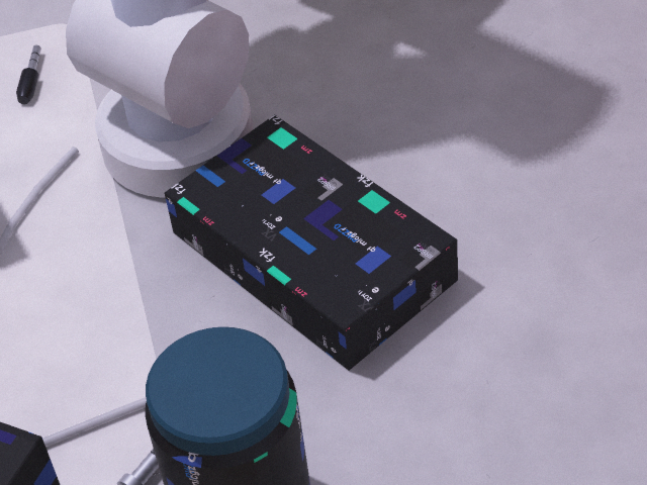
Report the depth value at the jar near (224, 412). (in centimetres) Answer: 73.7 cm
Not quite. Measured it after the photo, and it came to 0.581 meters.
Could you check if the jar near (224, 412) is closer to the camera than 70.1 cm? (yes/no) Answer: yes
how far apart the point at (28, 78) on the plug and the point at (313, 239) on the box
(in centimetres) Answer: 23 cm
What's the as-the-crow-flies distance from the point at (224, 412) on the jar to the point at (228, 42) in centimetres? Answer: 24.6 cm
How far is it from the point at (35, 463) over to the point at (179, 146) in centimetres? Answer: 22 cm
